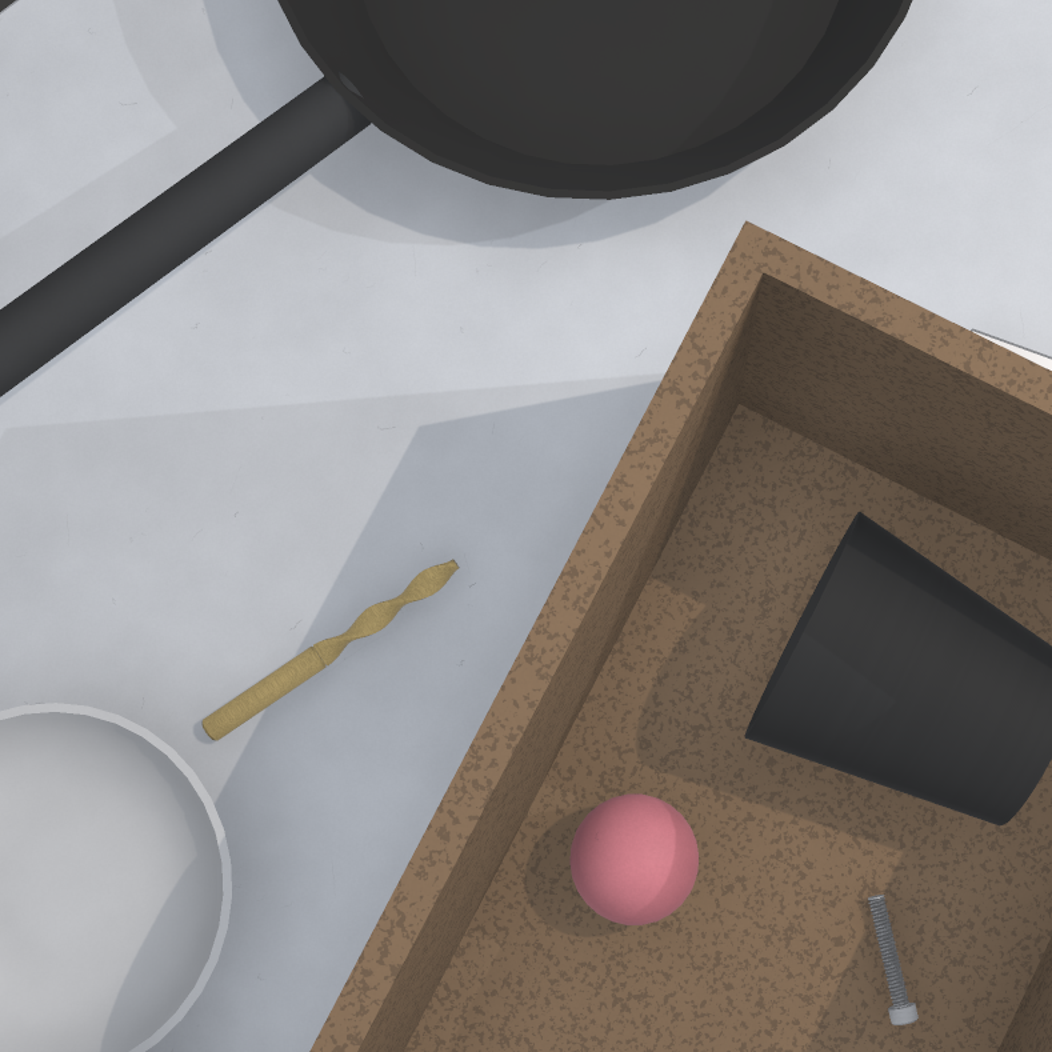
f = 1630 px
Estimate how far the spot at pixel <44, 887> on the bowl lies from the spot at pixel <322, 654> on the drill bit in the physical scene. about 12.4 cm
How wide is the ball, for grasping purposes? about 4.2 cm
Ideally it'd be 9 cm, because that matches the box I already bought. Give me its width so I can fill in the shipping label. about 4.2 cm
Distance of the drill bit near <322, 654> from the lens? about 57.1 cm
